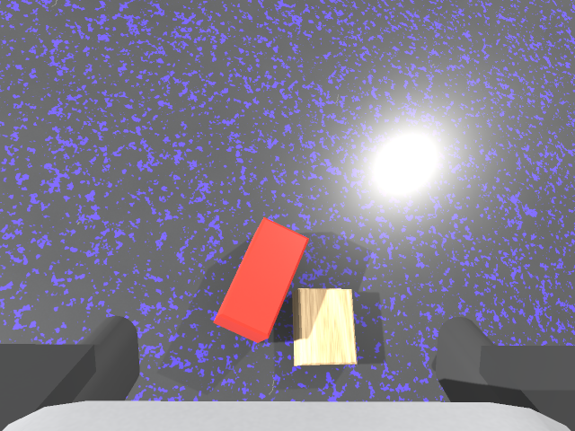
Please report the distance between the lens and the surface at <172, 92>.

around 289 mm

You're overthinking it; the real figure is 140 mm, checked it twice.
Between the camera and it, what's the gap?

140 mm

